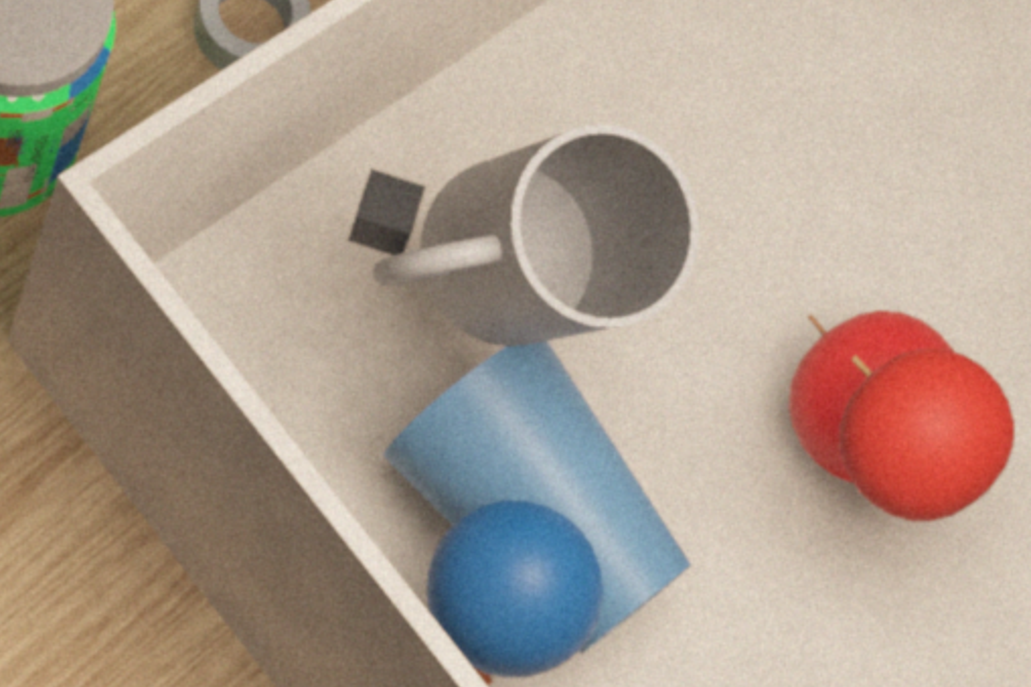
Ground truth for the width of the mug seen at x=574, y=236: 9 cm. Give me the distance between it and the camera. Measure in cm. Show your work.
Real size ≈ 9.0 cm (from the question)
Endpoints: (505, 154), (566, 335)
Size in pixels = √((566 − 505)² + (335 − 154)²) = 191 px
Focal length ≈ 3090 px
Distance = focal length × real size ÷ size in pixels = 3090 × 9.0 ÷ 191 = 145.6 cm
